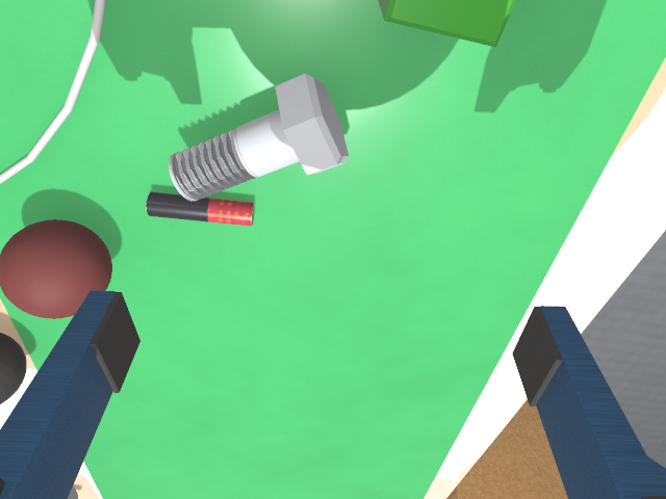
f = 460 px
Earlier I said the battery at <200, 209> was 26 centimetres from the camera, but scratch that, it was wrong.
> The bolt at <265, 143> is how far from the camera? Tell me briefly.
The bolt at <265, 143> sits about 16 centimetres away.
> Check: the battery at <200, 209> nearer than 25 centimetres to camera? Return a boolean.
True
